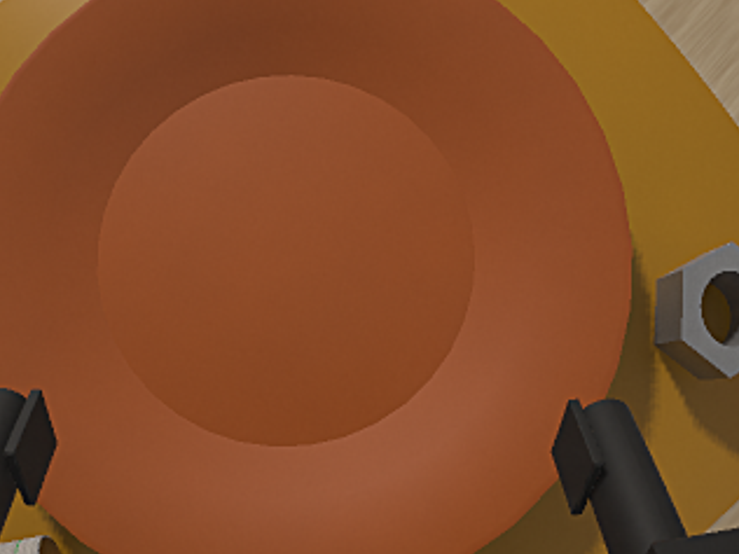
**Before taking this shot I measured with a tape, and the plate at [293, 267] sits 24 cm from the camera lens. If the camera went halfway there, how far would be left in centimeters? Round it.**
12 cm

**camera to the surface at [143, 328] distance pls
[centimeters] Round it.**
roughly 23 cm

